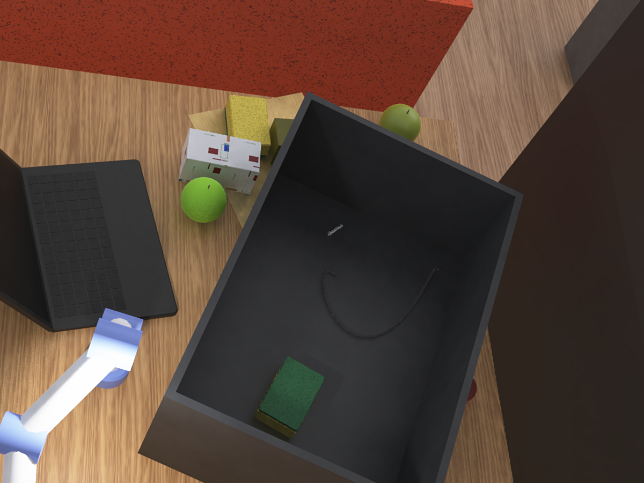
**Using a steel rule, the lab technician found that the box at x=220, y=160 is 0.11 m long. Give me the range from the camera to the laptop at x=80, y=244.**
1.42 m

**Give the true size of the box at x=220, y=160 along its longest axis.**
0.11 m

